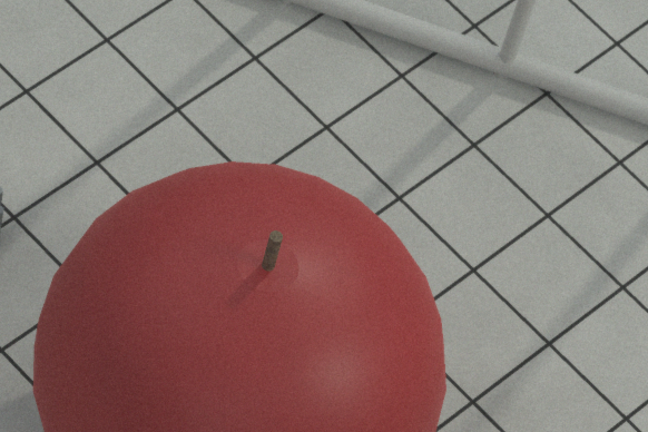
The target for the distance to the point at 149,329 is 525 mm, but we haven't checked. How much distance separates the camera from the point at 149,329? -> Approximately 623 mm
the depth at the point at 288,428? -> Approximately 621 mm
